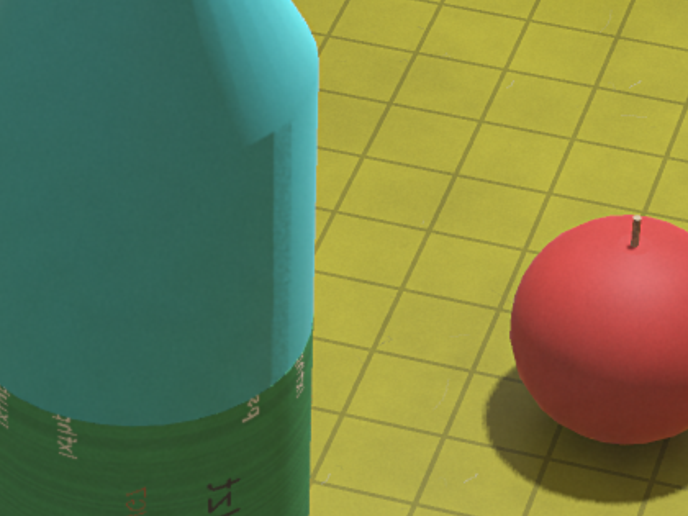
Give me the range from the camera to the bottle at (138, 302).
0.815 meters

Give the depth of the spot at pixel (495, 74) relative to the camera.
1.229 meters

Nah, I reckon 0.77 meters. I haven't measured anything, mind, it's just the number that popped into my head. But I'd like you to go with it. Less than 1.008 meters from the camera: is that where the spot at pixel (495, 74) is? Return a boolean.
false

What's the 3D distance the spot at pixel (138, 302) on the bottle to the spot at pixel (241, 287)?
0.026 meters

